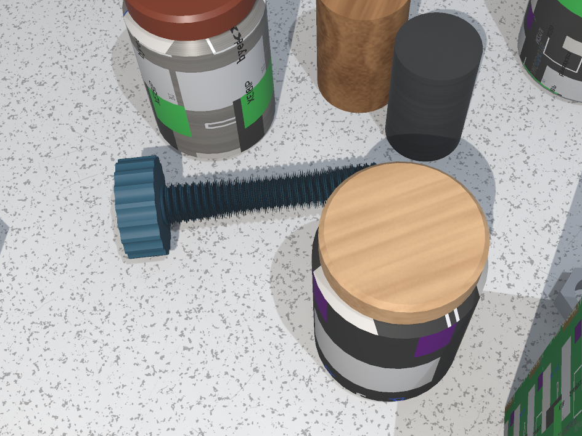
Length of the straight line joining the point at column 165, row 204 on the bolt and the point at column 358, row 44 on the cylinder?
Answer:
0.12 m
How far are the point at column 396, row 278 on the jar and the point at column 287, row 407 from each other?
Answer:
0.114 m
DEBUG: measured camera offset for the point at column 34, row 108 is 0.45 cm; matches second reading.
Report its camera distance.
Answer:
About 0.45 m, going by the photo. Is 0.45 cm a typo?
